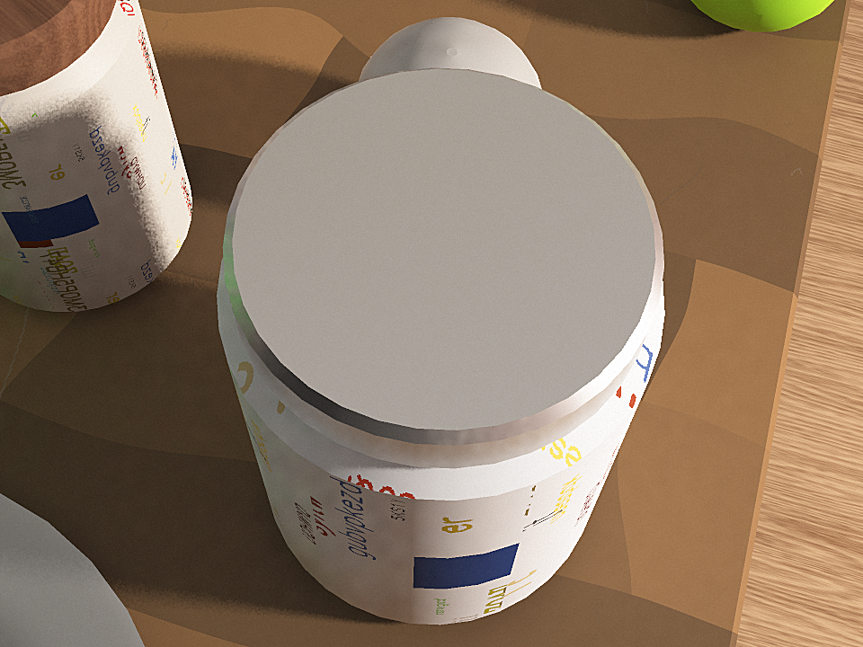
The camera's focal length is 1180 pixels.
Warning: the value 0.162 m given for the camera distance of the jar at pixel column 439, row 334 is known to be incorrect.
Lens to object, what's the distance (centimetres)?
21
